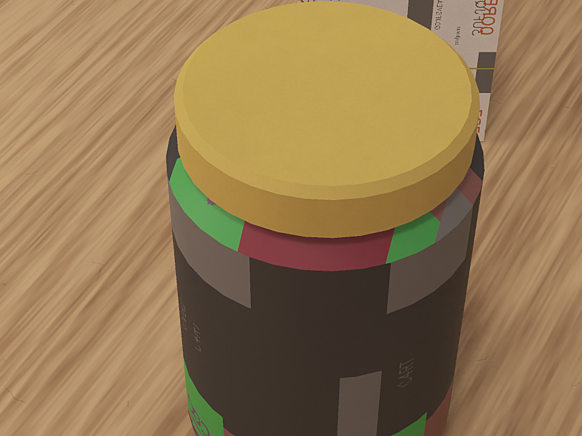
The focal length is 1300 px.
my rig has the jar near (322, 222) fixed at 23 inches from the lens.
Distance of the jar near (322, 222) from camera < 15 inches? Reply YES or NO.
NO
